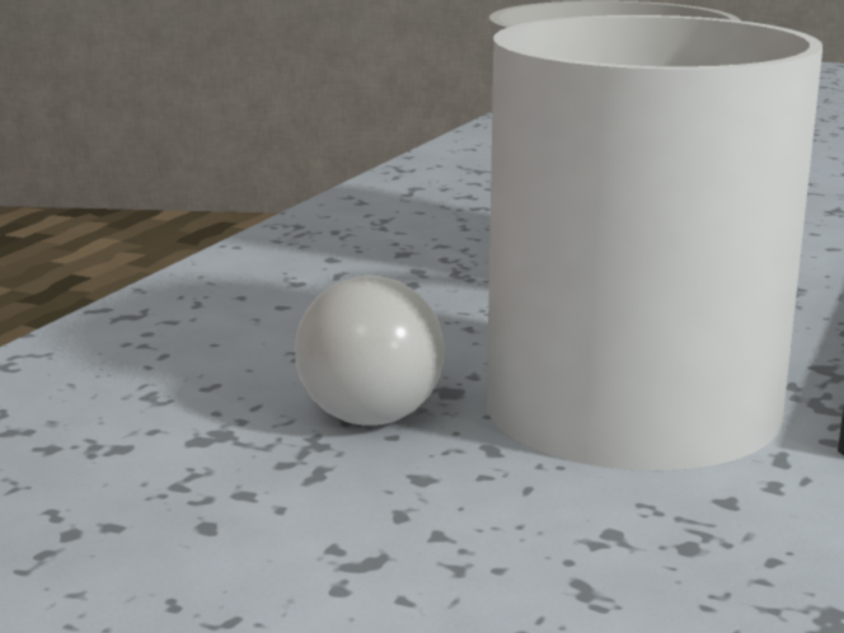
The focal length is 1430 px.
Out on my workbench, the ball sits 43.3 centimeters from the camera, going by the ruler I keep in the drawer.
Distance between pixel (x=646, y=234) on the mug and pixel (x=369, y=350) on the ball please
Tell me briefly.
Straight-line distance, pixel (x=646, y=234) on the mug to pixel (x=369, y=350) on the ball: 9 centimeters.
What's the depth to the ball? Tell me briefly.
The ball sits 43.3 centimeters from the camera.
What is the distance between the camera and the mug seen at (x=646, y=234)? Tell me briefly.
Measured from the camera, the mug seen at (x=646, y=234) is 40.3 centimeters away.
